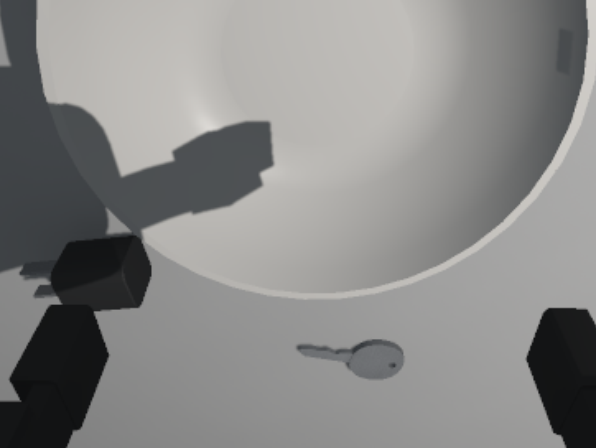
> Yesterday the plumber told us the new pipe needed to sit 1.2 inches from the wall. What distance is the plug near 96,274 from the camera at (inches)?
approx. 8.2 inches
